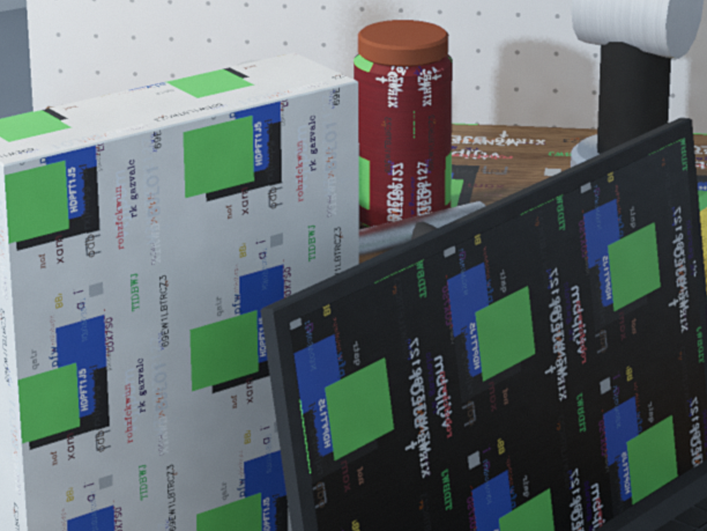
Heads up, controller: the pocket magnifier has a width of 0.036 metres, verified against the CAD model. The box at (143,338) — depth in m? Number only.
1.169

